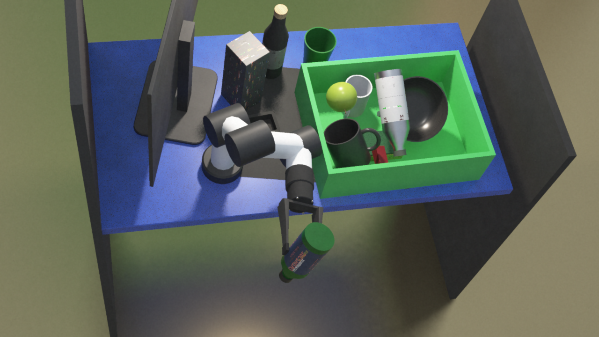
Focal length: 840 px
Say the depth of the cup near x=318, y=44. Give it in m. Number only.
2.12

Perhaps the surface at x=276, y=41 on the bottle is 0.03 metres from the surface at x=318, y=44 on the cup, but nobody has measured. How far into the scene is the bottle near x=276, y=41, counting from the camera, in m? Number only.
1.98

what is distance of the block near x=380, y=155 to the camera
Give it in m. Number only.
1.96

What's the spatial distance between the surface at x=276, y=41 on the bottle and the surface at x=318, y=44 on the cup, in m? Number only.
0.17

